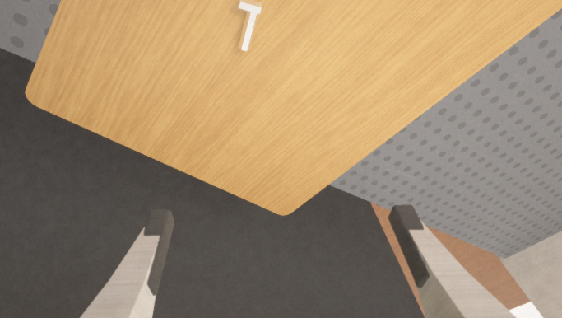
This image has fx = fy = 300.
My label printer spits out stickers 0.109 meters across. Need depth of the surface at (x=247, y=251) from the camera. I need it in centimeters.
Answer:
about 56.9 centimeters
